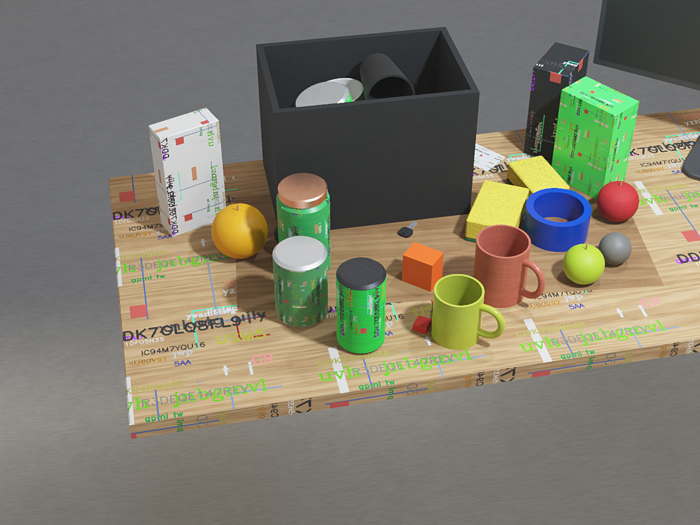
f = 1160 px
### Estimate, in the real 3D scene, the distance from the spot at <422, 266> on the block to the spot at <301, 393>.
around 27 cm

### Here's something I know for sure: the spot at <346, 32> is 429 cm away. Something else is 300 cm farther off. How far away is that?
729 cm

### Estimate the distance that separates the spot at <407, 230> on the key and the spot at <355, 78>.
around 29 cm

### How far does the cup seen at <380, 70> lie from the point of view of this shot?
around 188 cm

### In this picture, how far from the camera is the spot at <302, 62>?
around 196 cm

